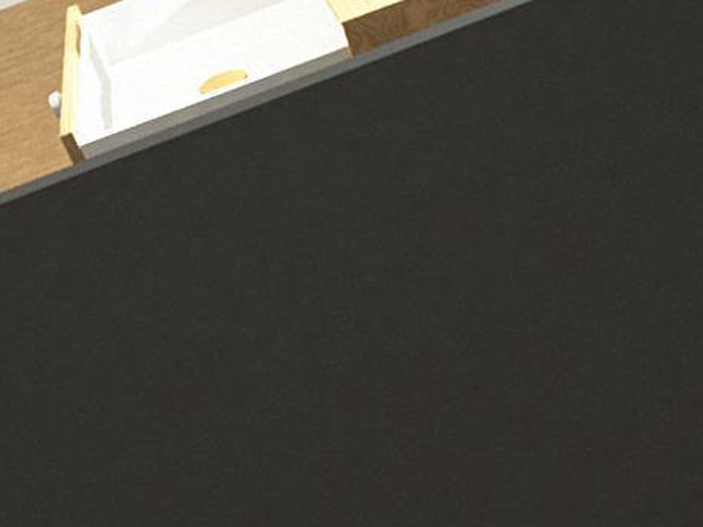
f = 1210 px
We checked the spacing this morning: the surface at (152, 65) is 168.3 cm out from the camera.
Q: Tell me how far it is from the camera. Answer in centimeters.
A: 168.3 cm
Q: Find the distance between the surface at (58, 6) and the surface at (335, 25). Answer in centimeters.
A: 552.8 cm
